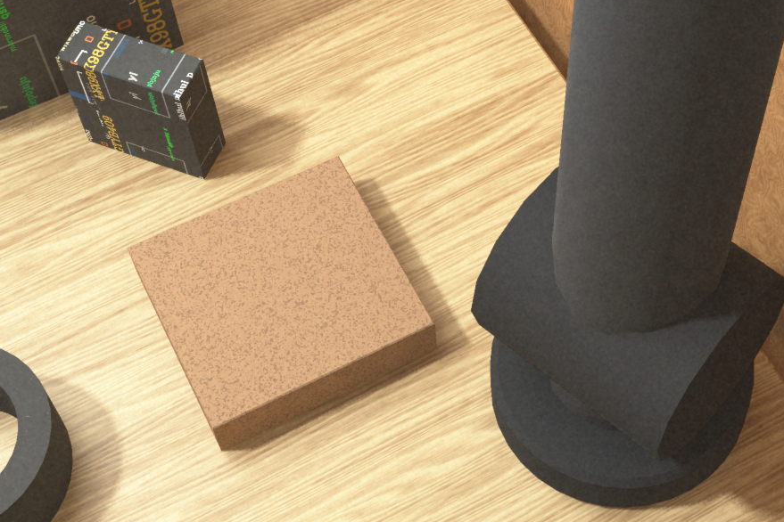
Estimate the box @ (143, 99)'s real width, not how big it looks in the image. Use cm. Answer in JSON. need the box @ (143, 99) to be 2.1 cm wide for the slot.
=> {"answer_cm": 9.5}
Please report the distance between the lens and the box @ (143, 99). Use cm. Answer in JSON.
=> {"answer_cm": 91.2}
